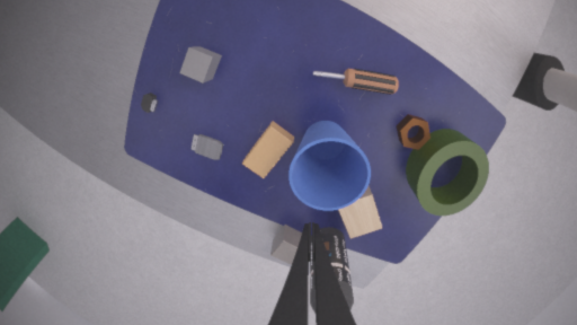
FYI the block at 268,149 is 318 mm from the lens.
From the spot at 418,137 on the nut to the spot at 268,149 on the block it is 195 mm.
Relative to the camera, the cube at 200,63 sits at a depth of 269 mm.
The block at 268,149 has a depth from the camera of 318 mm.
